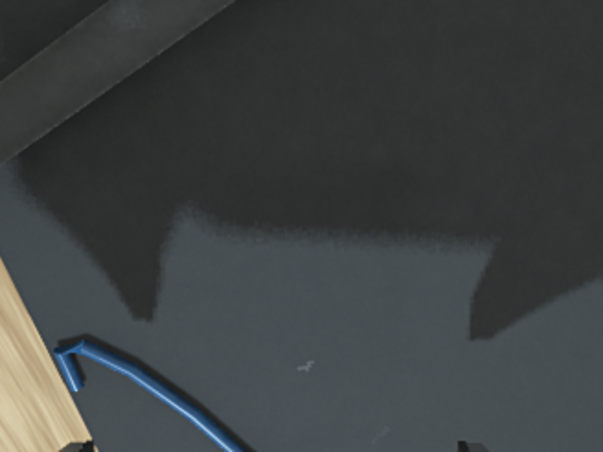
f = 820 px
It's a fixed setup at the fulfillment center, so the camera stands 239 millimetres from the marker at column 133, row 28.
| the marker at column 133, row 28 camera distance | 239 millimetres |
